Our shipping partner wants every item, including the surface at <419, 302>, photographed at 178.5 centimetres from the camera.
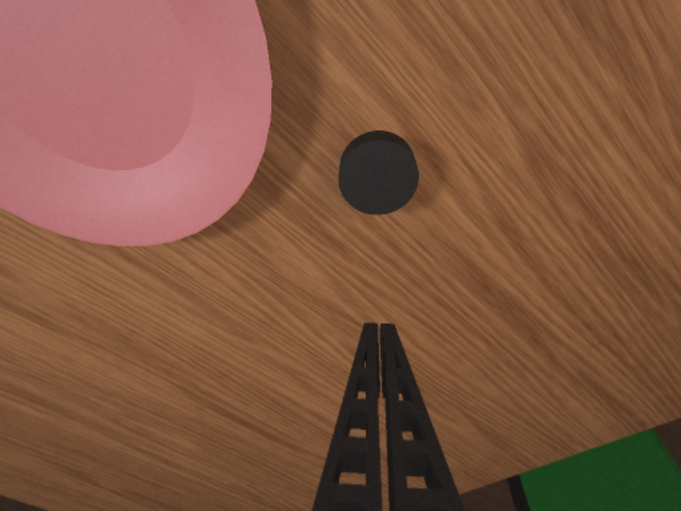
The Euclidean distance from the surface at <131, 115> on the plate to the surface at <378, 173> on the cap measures 16 centimetres.
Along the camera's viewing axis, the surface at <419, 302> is 32.6 centimetres out.
